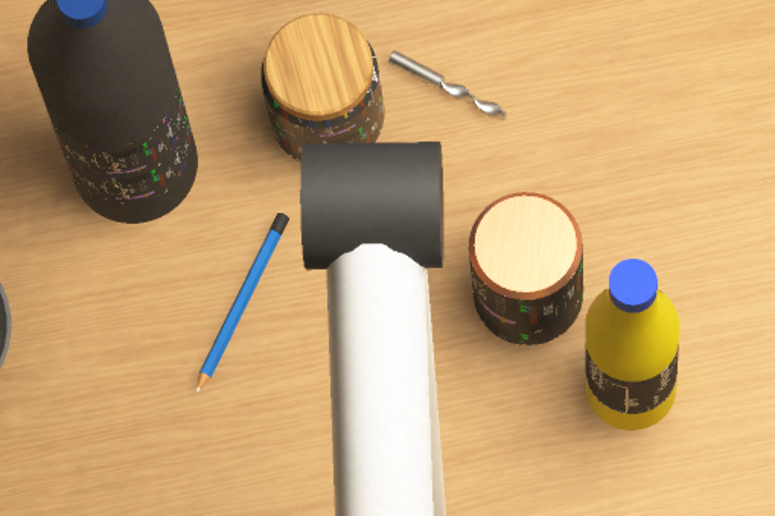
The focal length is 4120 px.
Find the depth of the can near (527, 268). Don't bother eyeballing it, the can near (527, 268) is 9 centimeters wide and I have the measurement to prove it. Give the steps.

Physical span ≈ 9.0 cm (given)
Opposite edges: (471, 268), (582, 268)
Apparent span = 582 - 471 = 111 px
Distance = focal length · physical span / apparent span = 4120 · 9.0 / 111 = 334.1 cm
